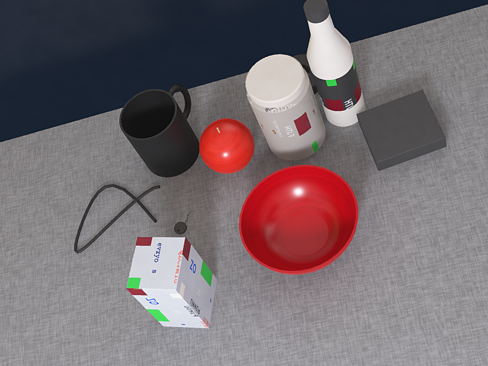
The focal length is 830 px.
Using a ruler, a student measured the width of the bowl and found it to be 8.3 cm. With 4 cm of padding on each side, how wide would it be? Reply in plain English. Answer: That comes to 16.3 cm.
